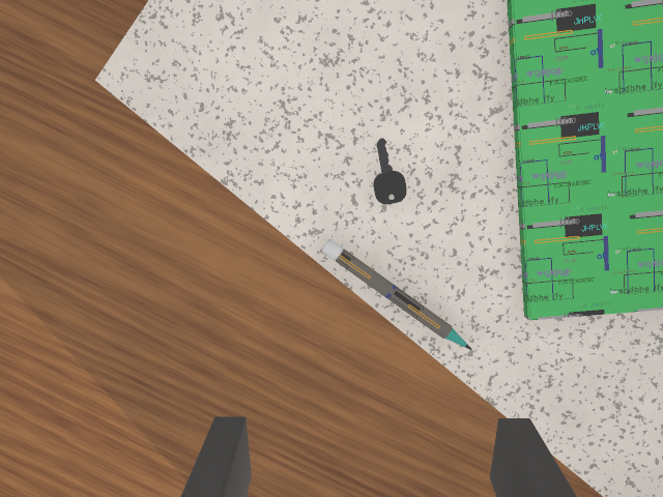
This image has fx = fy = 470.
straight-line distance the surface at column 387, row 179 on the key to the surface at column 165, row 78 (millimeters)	172
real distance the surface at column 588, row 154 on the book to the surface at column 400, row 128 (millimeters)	124
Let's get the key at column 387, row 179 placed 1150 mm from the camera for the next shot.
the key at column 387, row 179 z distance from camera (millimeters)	324
